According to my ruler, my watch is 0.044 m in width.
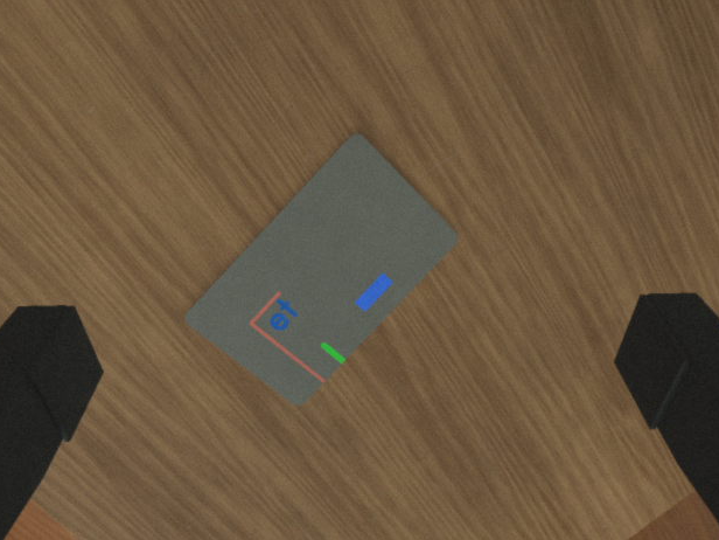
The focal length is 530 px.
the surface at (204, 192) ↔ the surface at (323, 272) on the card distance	0.05 m.
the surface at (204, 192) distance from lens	0.17 m.
